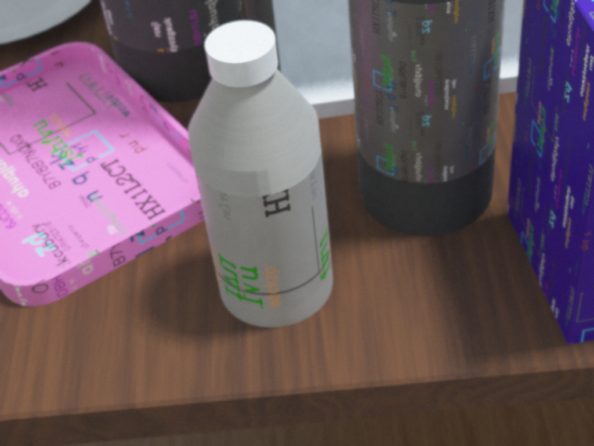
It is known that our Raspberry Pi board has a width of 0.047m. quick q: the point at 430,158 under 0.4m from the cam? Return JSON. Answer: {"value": false}
